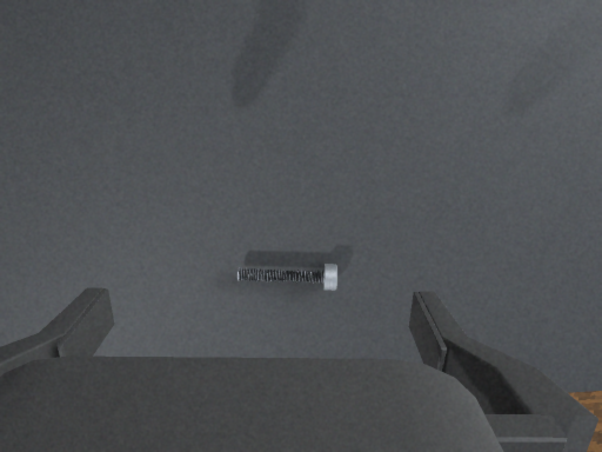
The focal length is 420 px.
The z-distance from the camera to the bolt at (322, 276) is 180mm.
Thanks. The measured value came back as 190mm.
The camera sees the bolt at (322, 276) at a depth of 190mm.
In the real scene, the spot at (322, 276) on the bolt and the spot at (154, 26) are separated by 122mm, point to point.
